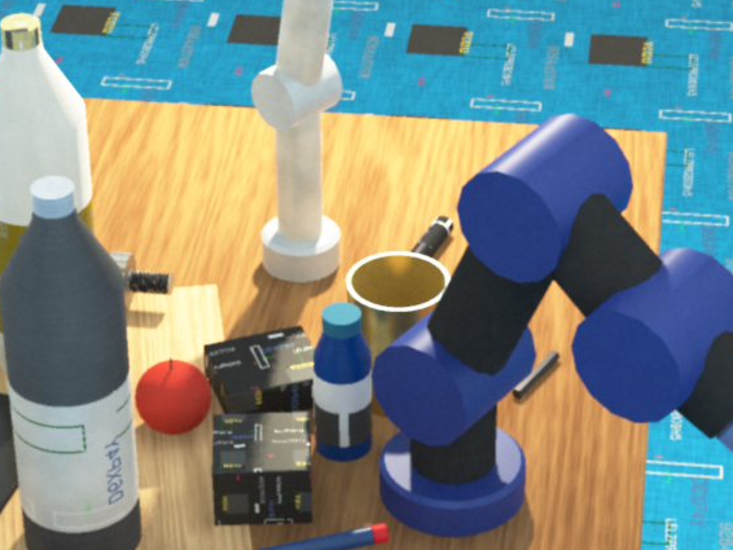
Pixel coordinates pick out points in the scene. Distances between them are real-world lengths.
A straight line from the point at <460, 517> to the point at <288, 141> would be 0.4 m long.
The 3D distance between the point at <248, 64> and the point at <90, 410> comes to 2.24 m.
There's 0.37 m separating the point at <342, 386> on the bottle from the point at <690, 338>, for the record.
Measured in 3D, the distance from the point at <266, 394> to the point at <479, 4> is 2.19 m.
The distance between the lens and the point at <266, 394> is 2.03 m.
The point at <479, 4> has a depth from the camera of 4.14 m.
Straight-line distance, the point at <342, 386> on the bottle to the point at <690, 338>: 0.37 m.
